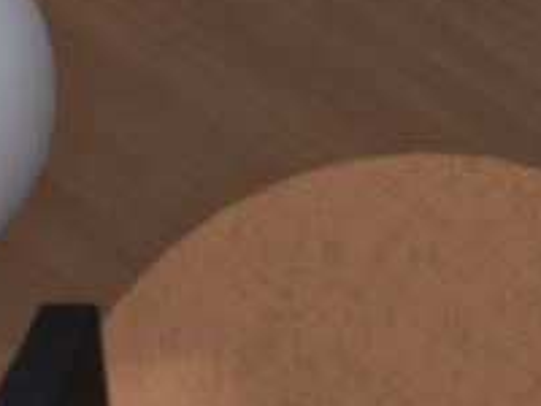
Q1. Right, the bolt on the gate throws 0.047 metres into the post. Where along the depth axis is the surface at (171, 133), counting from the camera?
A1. 0.163 metres

